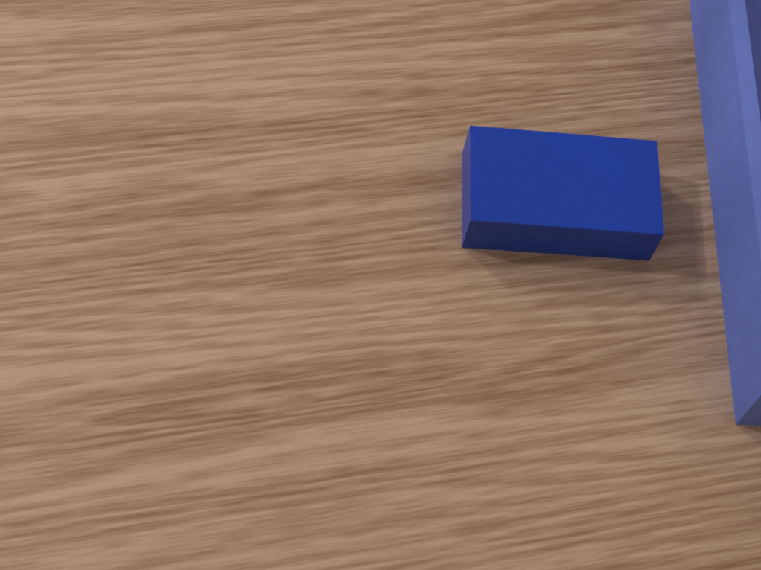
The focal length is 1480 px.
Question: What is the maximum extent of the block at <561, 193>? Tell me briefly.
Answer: around 7.7 cm

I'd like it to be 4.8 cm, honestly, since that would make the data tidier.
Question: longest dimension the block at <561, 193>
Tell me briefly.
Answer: Estimated 7.7 cm.

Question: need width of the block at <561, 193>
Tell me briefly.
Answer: 4.7 cm or so.

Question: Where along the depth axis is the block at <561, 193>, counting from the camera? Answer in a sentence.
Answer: I'd estimate 56 cm.

